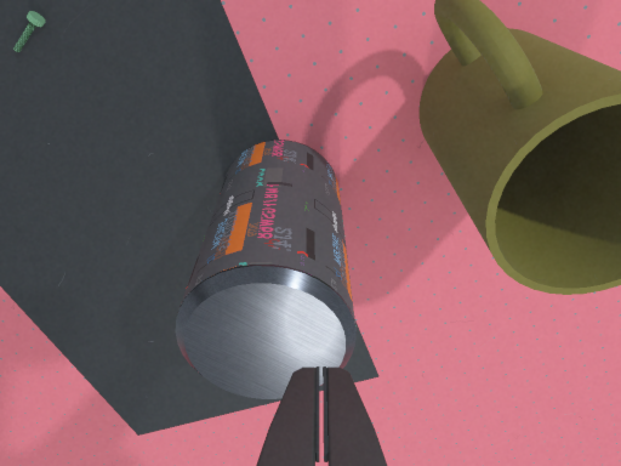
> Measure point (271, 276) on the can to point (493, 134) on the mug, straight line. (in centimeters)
8.9 centimetres
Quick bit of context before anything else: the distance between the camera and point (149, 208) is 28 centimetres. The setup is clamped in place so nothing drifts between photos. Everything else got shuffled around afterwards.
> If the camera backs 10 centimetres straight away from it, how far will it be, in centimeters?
38 centimetres
